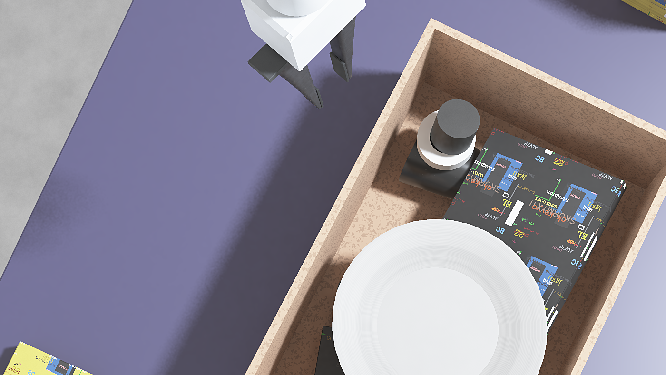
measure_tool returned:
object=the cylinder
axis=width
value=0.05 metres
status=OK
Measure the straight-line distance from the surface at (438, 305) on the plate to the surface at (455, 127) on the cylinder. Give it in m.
0.21 metres
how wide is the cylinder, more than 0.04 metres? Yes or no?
yes
